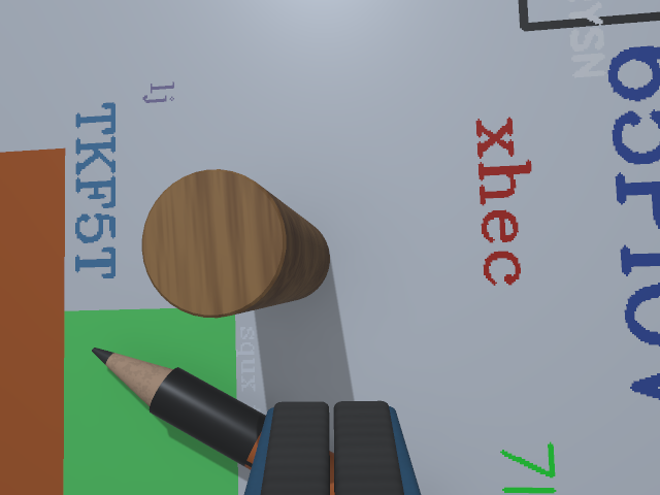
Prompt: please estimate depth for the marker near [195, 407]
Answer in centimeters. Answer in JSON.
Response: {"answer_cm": 17.3}

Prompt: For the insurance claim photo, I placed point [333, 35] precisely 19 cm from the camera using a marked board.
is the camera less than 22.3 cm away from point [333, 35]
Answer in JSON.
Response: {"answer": true}

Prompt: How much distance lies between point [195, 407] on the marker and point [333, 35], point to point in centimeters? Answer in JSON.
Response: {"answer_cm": 14.4}

